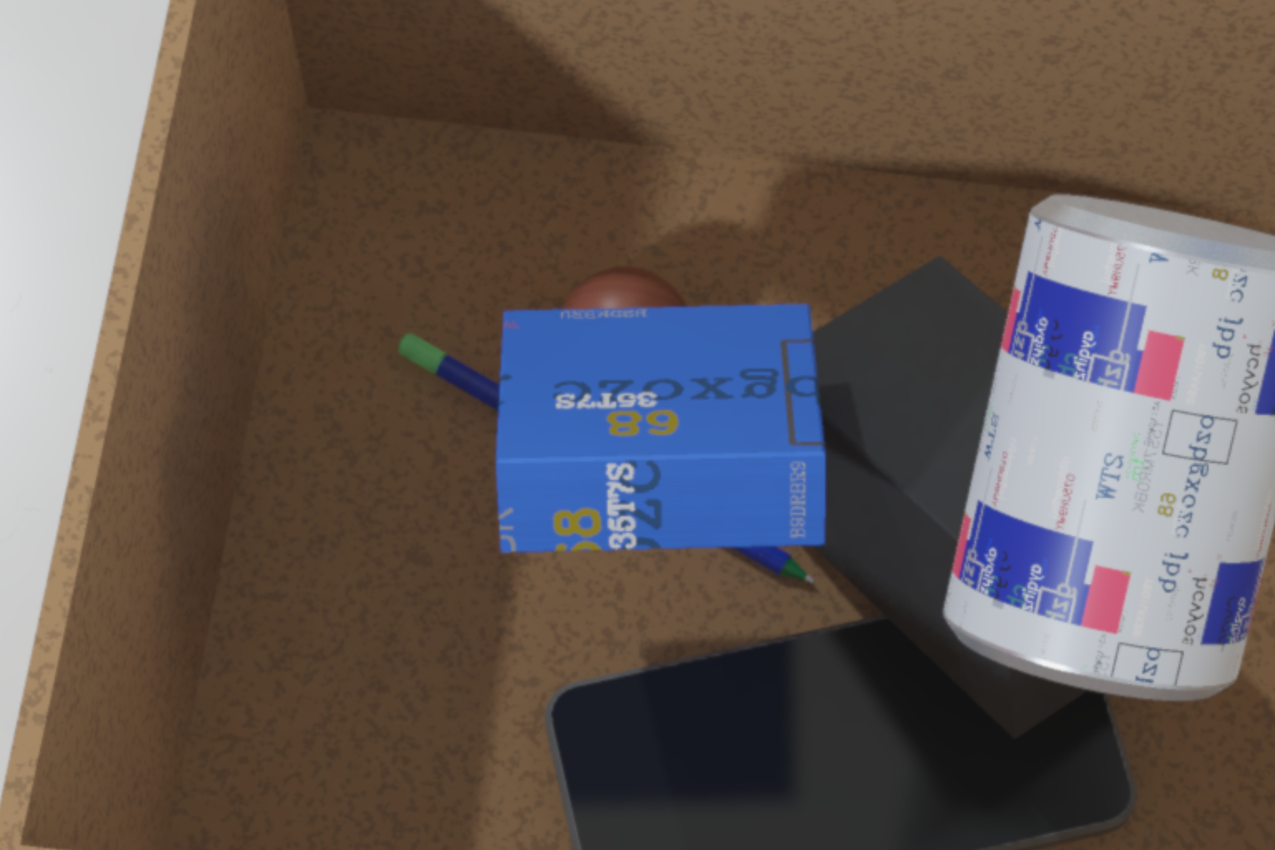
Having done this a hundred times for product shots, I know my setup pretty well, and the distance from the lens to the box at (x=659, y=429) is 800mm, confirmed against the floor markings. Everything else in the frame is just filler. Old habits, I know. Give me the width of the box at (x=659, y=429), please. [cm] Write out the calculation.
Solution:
Depth = 80.0 cm (as stated)
Edges: (499, 432), (821, 424)
Size in pixels = √((821 - 499)² + (432 - 424)²) = 322 px
Focal length ≈ 3280 px
True size = depth · size in pixels / focal length = 80.0 · 322 / 3280 = 7.9 cm
